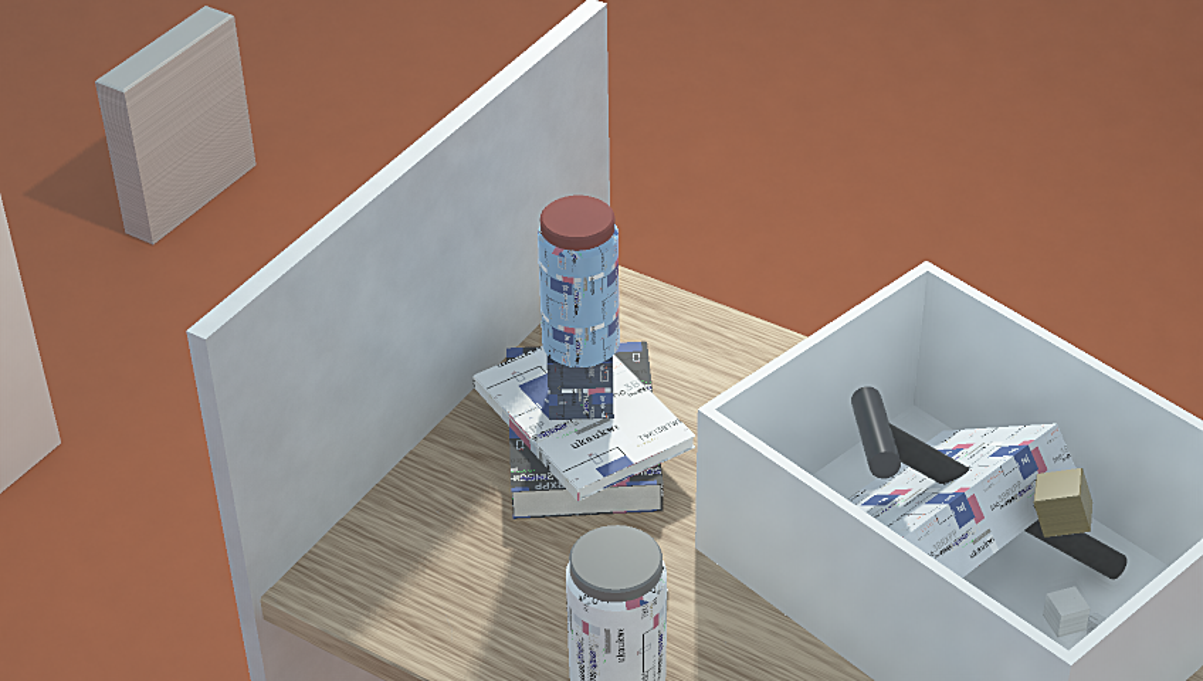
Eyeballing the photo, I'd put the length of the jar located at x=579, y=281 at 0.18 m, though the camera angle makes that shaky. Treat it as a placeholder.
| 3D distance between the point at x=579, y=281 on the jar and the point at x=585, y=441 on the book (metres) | 0.18 |
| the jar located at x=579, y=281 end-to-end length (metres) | 0.16 |
